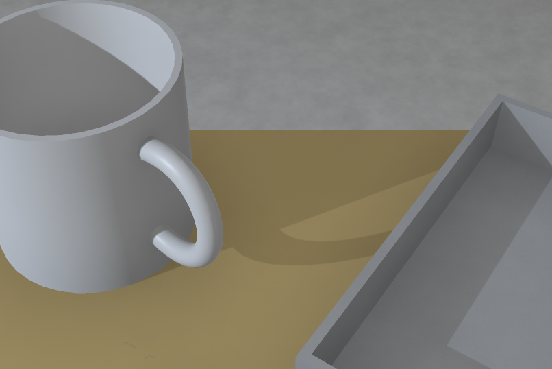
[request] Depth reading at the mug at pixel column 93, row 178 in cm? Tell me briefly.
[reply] About 30 centimeters.
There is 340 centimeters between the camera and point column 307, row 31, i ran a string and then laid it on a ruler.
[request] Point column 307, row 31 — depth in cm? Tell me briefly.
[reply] Based on your figure, 340 centimeters.
